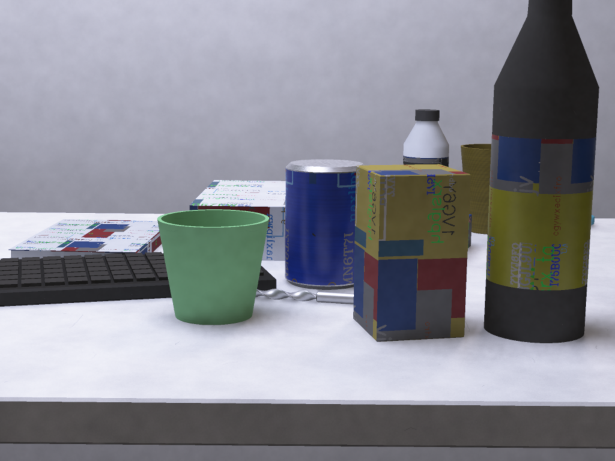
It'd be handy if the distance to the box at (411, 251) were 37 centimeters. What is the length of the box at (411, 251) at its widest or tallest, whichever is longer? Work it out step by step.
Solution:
Distance ≈ 75.9 cm
Edge pixels: (410, 340), (413, 164)
Apparent size = sqrt((413 - 410)^2 + (340 - 164)^2) = 176 px
Focal length ≈ 1020 px
Physical size = distance * apparent size / focal length = 75.9 * 176 / 1020 = 13.1 cm
